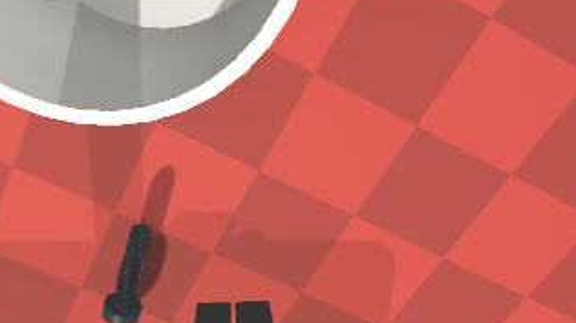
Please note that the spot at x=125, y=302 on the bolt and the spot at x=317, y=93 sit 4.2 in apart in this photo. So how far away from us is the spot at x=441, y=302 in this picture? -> 9.6 in
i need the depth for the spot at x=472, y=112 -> 8.3 in
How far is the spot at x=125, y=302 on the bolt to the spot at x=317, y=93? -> 4.2 in
